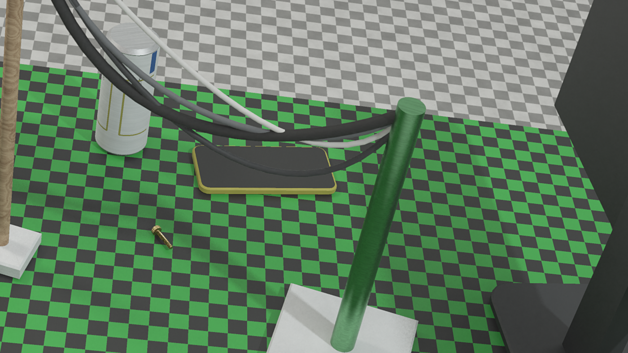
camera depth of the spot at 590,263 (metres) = 1.42
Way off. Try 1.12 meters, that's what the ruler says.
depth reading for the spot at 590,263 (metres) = 1.12
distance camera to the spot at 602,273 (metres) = 0.97
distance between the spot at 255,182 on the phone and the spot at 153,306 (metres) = 0.16
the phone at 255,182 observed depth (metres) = 1.11
